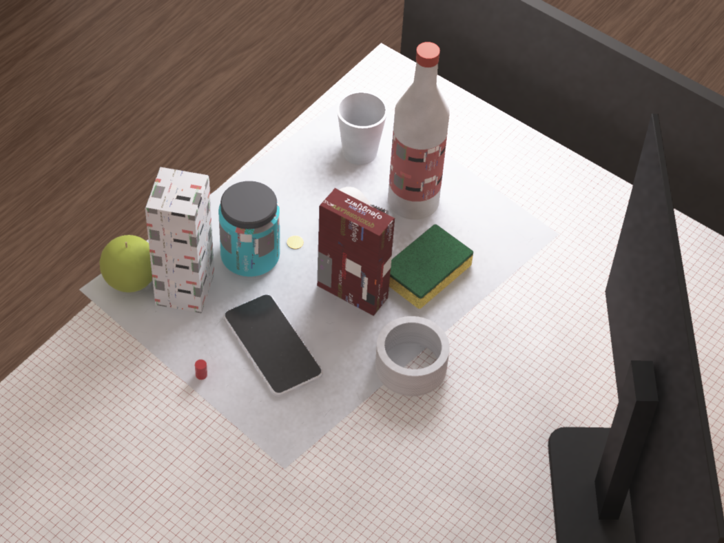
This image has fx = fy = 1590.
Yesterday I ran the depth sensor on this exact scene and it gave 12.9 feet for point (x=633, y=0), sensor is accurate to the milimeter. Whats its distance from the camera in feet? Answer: 12.9 feet
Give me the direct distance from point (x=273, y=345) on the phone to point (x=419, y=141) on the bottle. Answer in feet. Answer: Approximately 1.1 feet
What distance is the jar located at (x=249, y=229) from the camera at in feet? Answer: Approximately 7 feet
